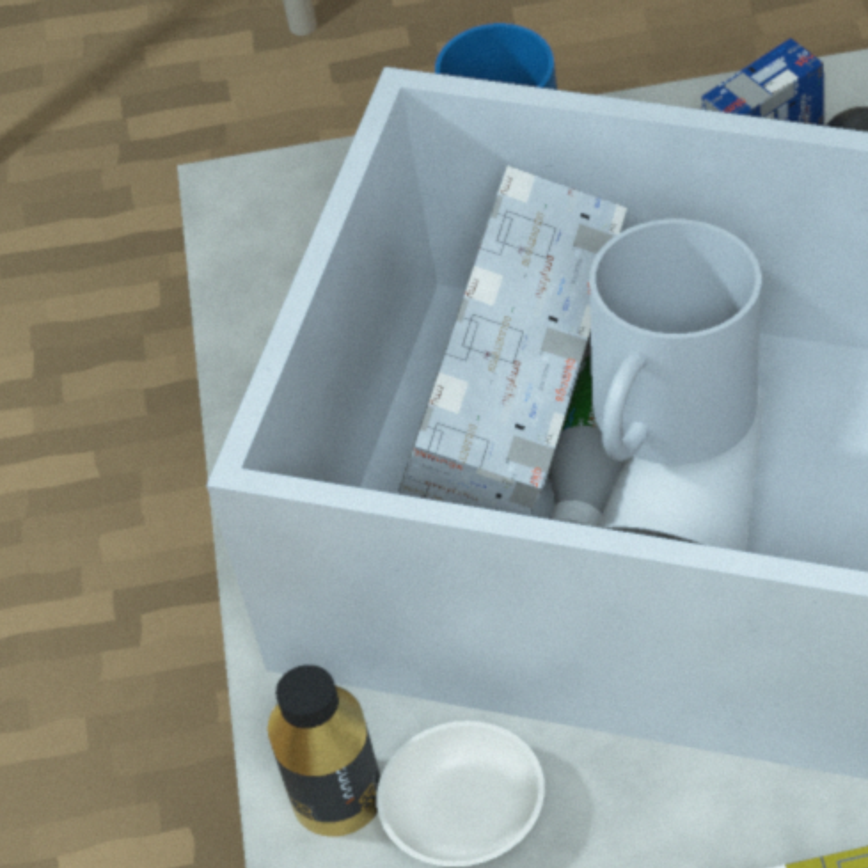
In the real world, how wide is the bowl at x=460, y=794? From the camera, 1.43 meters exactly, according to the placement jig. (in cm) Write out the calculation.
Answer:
Depth: about 143.0 cm (given)
Endpoints: (387, 830), (535, 756)
Span in pixels = sqrt((535 - 387)^2 + (830 - 756)^2) = 165 px
Focal length: about 2720 px
Actual span = depth * span in pixels / focal length = 143.0 * 165 / 2720 = 8.7 cm
